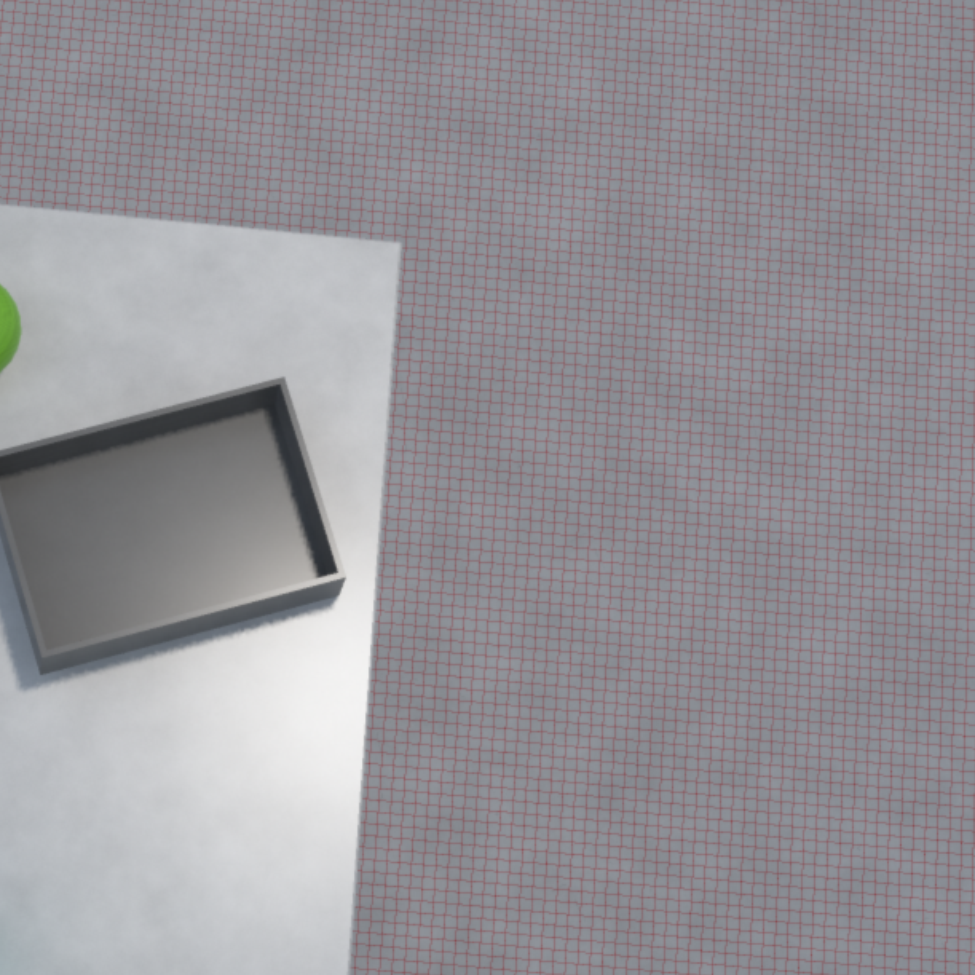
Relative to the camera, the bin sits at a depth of 2.8 m.
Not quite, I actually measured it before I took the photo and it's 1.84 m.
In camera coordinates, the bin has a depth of 1.84 m.
